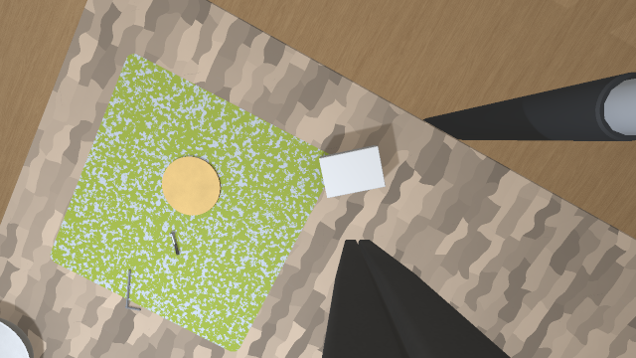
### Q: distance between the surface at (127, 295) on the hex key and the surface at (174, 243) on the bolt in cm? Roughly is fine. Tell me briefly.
approx 13 centimetres

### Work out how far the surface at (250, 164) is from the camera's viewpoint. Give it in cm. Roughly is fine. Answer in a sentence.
It's about 45 centimetres away.

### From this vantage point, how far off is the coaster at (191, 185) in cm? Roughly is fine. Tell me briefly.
46 centimetres or so.

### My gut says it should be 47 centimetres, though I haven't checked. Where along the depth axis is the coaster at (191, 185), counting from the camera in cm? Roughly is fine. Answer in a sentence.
It's about 46 centimetres away.

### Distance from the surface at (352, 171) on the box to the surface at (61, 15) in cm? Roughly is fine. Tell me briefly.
About 157 centimetres apart.

